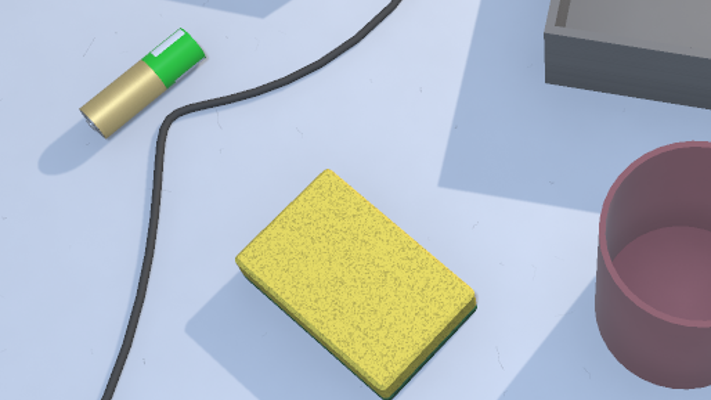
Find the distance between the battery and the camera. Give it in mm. 756 mm
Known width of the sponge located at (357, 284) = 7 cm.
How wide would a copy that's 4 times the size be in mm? 280 mm
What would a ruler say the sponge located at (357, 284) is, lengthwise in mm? 108 mm
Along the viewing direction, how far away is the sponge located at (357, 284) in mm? 707 mm
